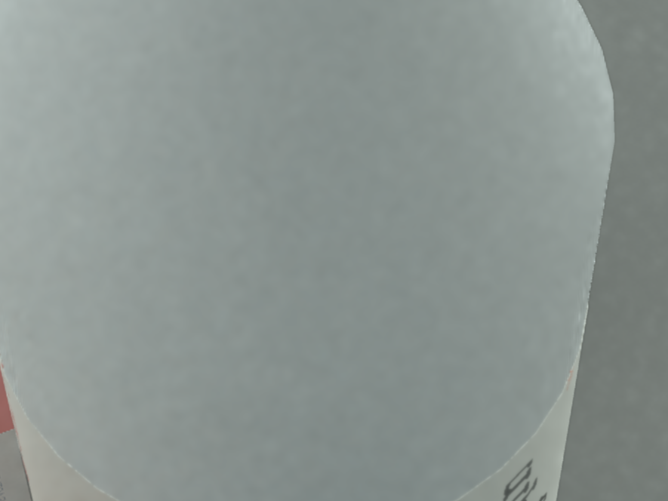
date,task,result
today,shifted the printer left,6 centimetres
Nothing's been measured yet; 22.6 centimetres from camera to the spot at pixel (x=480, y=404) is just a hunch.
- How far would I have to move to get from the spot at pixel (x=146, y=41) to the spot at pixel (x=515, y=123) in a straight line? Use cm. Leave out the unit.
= 4.1
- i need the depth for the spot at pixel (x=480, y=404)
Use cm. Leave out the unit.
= 27.8
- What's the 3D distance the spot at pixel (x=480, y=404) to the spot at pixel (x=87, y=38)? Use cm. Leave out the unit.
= 6.5
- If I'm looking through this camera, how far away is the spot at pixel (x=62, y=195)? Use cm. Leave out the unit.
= 25.8
